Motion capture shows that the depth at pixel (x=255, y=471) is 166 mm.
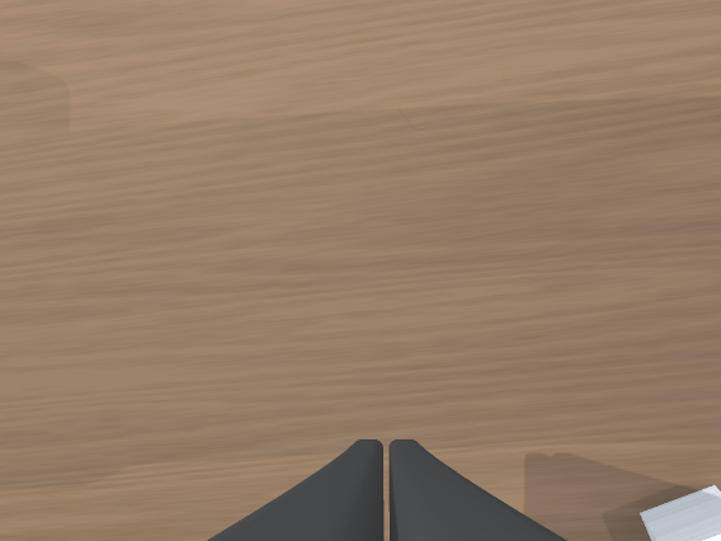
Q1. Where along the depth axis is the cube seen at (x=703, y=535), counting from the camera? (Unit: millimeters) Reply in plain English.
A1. The z-distance from the camera to the cube seen at (x=703, y=535) is 143 mm.

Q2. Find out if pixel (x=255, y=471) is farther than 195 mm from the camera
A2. No.

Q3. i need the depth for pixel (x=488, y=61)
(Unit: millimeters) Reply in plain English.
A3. Pixel (x=488, y=61) is at a depth of 149 mm.

